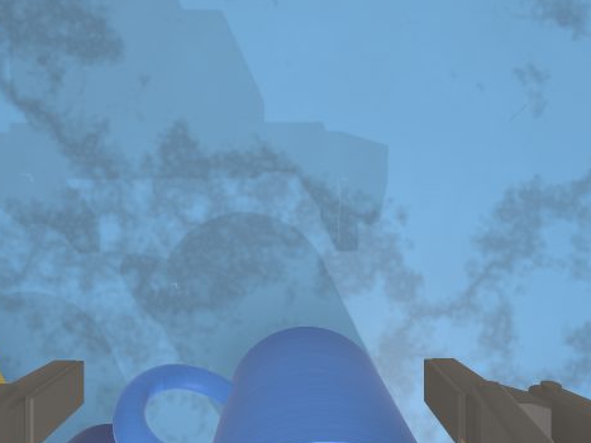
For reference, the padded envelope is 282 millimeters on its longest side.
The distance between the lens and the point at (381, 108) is 199 millimeters.
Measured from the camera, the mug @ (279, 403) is 129 millimeters away.
